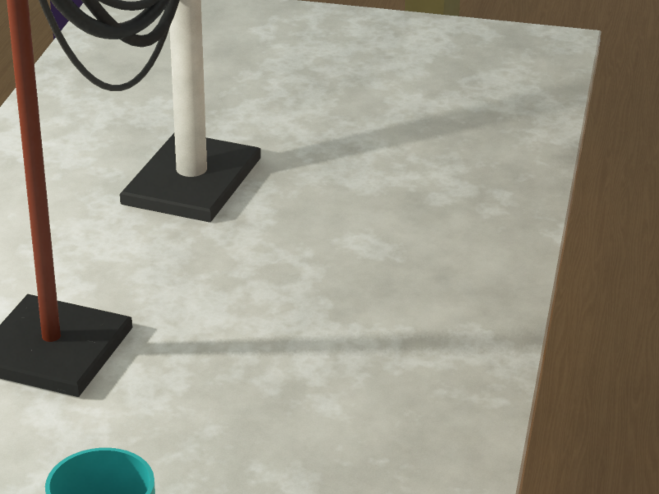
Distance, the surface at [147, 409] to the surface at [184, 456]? around 6.6 centimetres
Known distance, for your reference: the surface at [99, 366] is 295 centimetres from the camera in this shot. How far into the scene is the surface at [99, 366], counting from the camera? 295 centimetres
